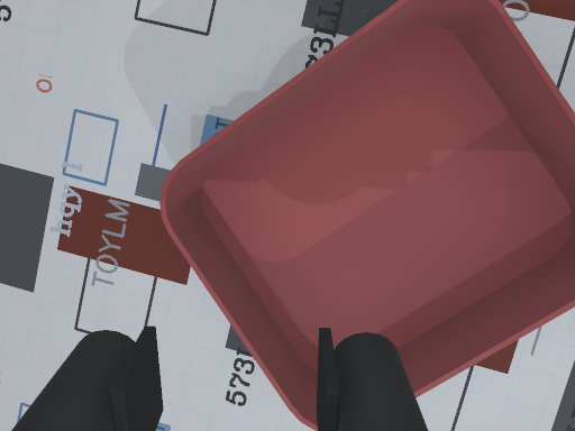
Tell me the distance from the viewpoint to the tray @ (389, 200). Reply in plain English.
8.4 inches from the camera.

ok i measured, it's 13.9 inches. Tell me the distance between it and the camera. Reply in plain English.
The camera is 13.9 inches from the tray @ (389, 200).

